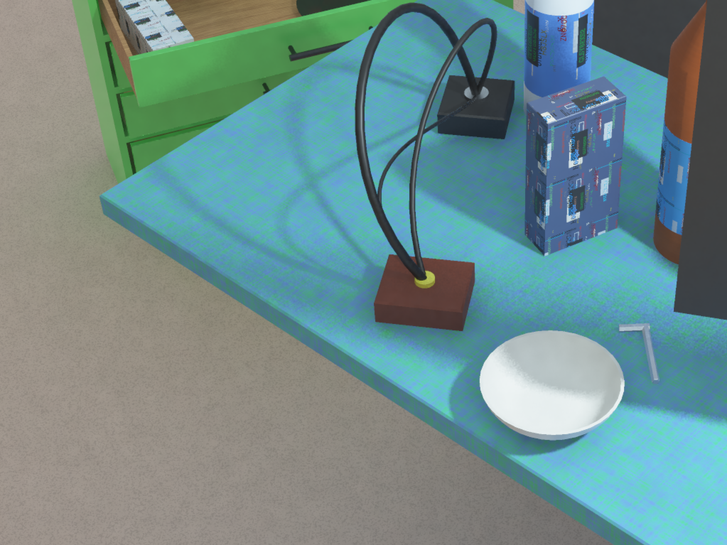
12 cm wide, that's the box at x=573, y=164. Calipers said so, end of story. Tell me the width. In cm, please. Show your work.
Actual size ≈ 12.0 cm (as stated)
No estimate is needed, so the answer is 12.0 cm.
